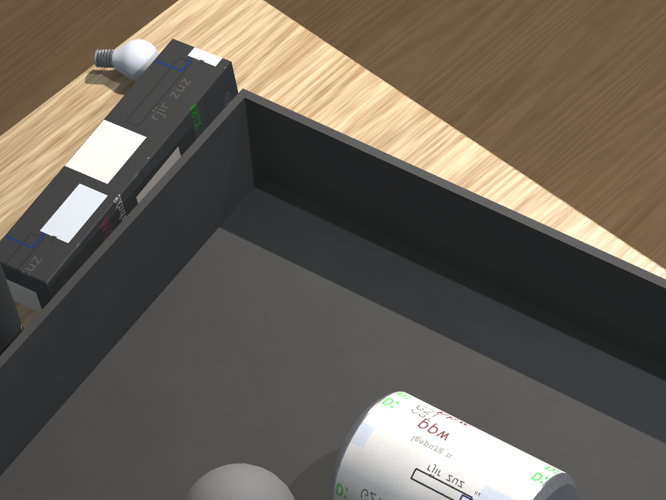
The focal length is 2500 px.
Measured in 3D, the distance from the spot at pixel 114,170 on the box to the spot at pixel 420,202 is 0.6 ft.
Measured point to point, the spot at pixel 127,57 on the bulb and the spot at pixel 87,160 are 0.3 ft apart.
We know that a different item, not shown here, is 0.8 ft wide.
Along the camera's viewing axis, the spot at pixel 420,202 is 4.6 ft out.
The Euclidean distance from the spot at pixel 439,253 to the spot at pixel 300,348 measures 0.3 ft.
